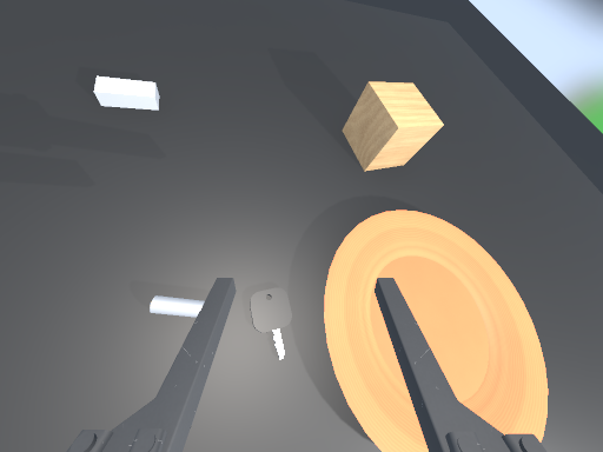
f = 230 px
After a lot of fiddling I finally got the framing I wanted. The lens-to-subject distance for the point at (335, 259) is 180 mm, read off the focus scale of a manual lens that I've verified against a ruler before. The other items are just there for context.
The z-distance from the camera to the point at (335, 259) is 180 mm.
